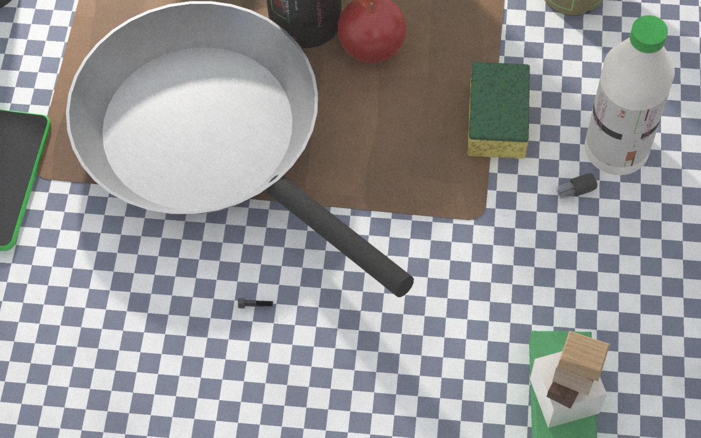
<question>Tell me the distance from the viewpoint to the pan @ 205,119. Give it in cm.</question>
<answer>~135 cm.</answer>
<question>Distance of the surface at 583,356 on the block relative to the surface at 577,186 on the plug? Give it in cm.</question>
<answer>~25.8 cm.</answer>
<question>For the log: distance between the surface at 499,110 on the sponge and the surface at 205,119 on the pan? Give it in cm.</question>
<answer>~28.6 cm.</answer>
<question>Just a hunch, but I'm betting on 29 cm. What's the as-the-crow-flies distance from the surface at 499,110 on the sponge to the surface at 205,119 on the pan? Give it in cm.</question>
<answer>~28.6 cm.</answer>
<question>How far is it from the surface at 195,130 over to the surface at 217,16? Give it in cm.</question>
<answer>~12 cm.</answer>
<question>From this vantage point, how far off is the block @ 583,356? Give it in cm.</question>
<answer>~107.7 cm.</answer>
